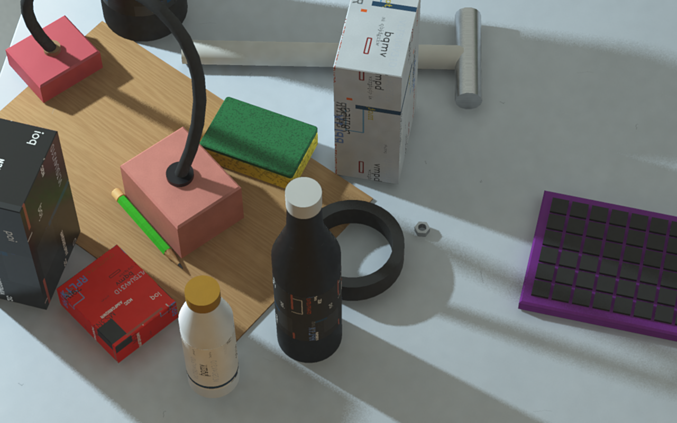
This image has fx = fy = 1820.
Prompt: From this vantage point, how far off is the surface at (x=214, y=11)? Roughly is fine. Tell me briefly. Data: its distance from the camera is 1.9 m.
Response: According to the information above, 1.9 m.

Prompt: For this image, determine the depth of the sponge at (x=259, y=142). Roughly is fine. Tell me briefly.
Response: The camera is 1.8 m from the sponge at (x=259, y=142).

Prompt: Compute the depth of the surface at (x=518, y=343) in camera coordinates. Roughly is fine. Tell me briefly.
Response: That's 1.7 m.

